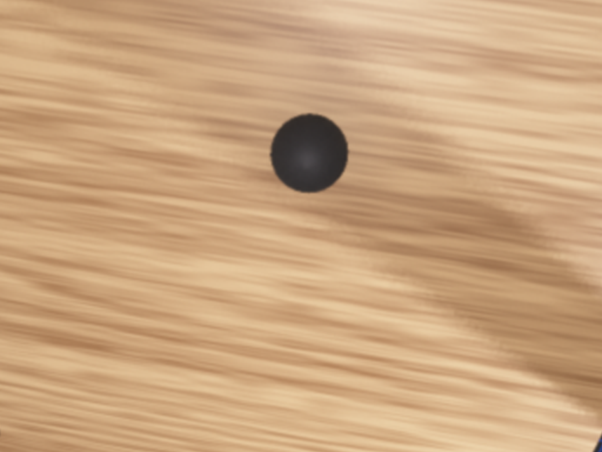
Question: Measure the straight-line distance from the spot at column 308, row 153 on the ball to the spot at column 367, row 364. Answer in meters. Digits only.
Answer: 0.152

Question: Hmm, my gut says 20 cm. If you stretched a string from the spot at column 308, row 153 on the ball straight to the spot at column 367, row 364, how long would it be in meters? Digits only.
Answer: 0.152

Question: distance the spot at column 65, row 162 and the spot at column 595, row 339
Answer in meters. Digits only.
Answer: 0.308

